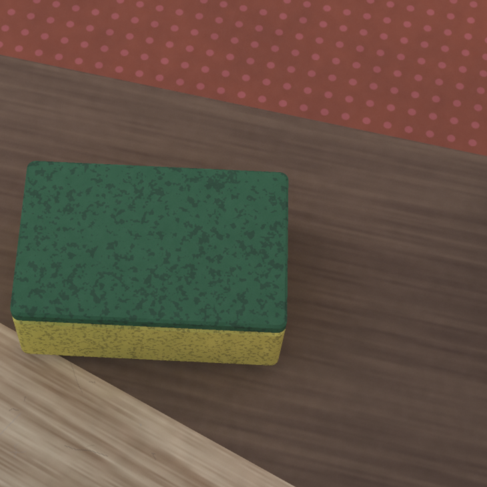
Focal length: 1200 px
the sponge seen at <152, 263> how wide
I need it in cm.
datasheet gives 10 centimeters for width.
The stated value is 10 centimeters.
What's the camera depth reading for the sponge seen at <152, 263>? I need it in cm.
It's 44.3 centimeters away.
